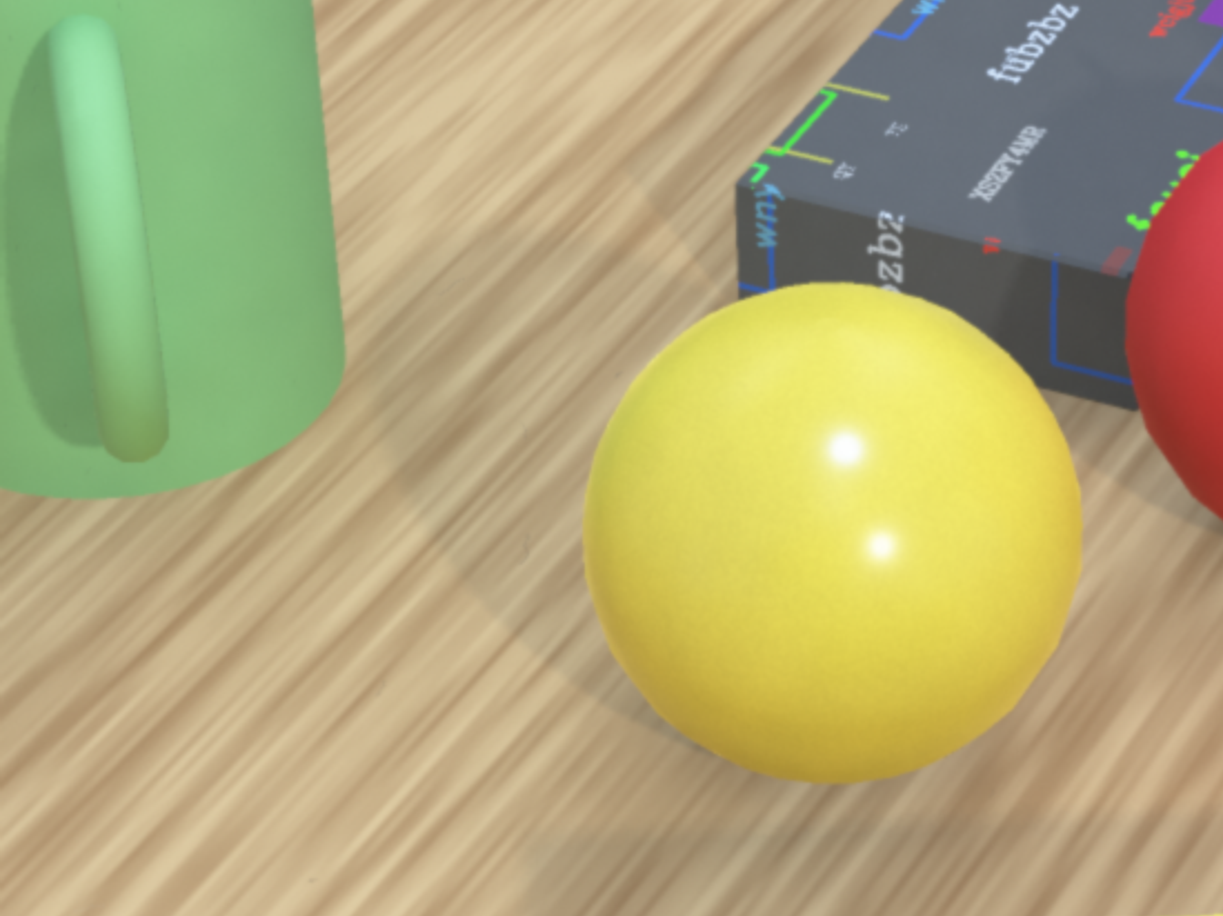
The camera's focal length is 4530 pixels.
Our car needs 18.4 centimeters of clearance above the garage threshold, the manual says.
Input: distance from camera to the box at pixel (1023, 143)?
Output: ~70.3 centimeters
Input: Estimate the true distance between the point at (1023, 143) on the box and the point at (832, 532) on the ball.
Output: ~14.5 centimeters
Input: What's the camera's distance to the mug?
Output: ~63.1 centimeters
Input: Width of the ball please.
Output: ~6.5 centimeters
